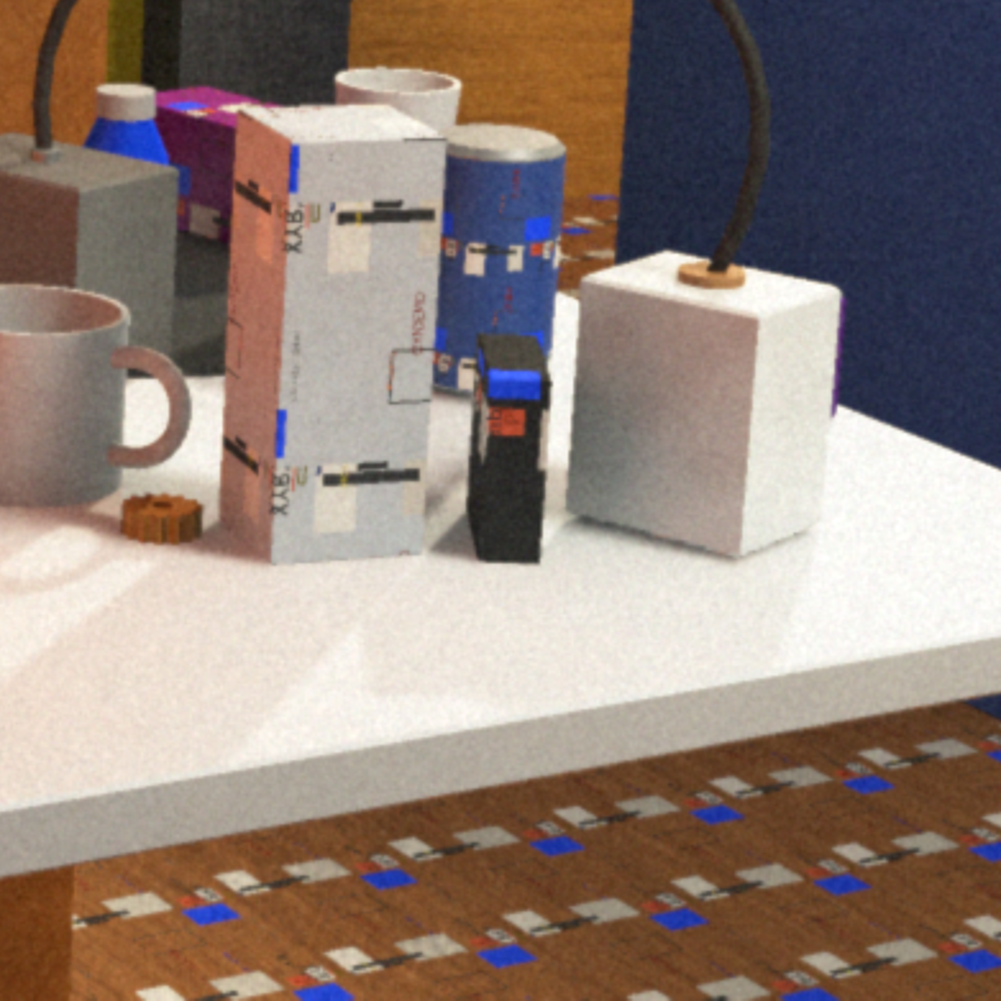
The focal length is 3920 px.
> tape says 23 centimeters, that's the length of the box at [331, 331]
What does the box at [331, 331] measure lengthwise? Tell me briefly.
23 centimeters.
